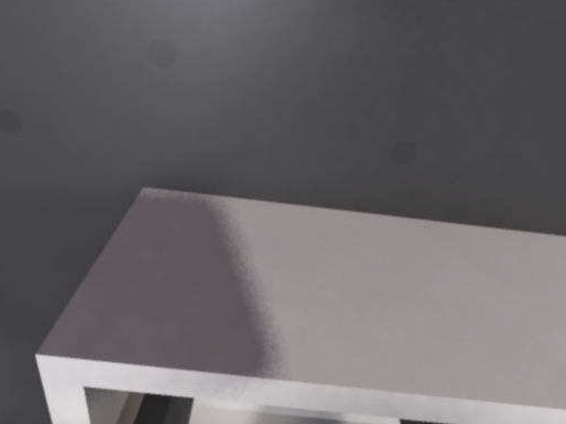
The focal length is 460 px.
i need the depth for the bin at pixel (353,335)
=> Approximately 9.6 centimeters
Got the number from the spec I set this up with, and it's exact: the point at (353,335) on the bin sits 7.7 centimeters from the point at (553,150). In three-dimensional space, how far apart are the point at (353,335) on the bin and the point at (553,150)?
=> 7.7 centimeters
